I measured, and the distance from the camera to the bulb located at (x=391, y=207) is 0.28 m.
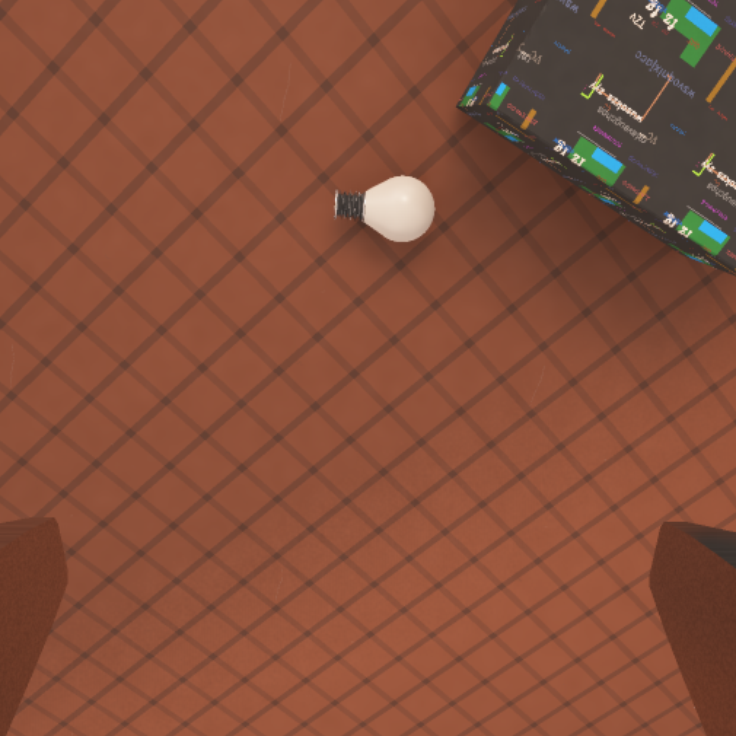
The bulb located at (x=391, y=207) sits 0.28 m from the camera.
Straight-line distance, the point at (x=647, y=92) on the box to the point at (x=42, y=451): 0.344 m.
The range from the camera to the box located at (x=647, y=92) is 0.233 m.
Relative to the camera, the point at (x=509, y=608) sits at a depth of 0.408 m.
